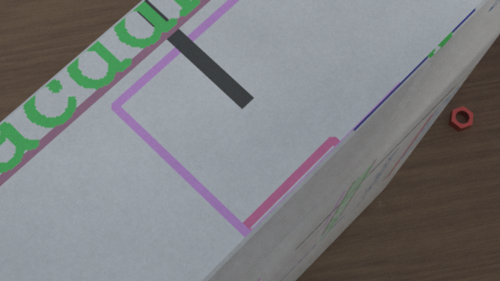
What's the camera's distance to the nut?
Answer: It's roughly 51.3 centimetres from the lens.
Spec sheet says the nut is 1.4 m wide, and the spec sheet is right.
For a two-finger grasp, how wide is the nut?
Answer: Roughly 1.4 centimetres. The 1.4 m figure must have the wrong number or unit.
